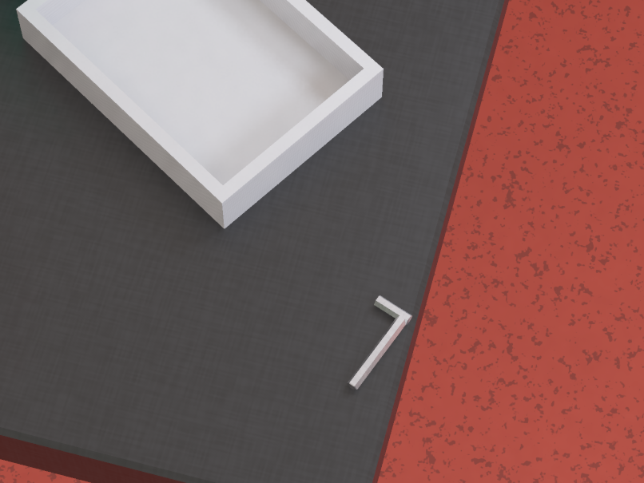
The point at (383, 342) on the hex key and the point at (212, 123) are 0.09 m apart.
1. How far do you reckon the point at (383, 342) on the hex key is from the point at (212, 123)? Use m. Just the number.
0.09
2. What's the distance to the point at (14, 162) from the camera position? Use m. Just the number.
0.63
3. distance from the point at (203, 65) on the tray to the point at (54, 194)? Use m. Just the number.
0.062
